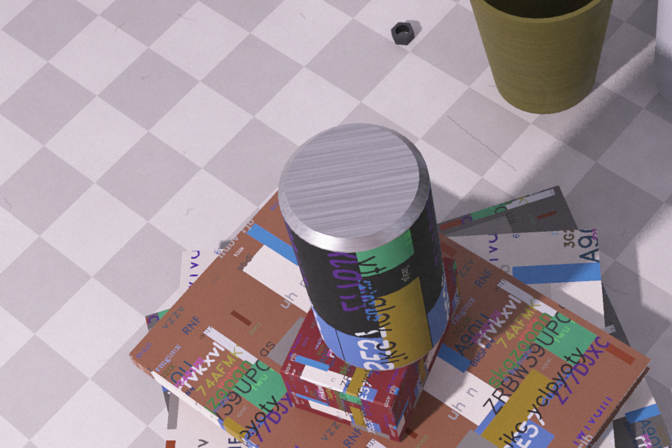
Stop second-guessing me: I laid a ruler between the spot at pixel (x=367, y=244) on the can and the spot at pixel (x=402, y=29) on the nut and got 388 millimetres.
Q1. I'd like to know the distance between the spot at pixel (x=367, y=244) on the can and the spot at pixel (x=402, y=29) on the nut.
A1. 388 millimetres

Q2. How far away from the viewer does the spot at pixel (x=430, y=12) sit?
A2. about 1085 millimetres

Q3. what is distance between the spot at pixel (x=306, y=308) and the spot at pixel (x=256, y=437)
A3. about 89 millimetres

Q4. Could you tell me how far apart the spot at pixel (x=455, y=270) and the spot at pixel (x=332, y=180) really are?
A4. about 161 millimetres

